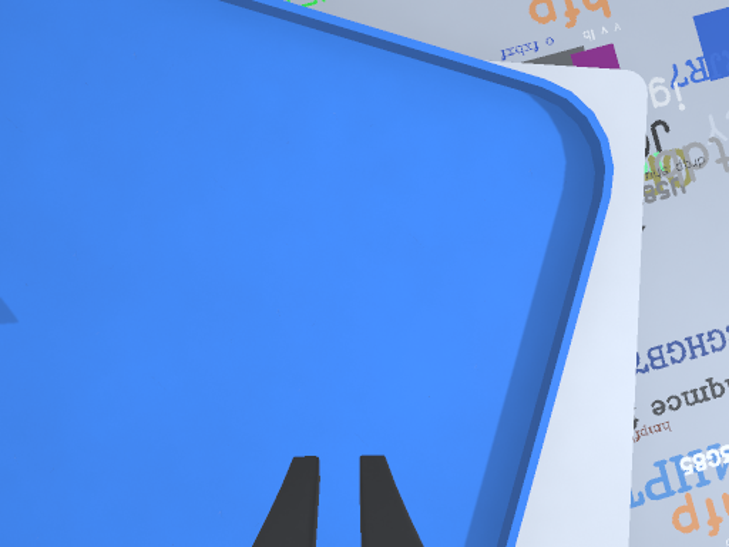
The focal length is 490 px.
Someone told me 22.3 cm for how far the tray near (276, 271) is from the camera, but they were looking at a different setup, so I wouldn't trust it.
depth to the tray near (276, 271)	20.1 cm
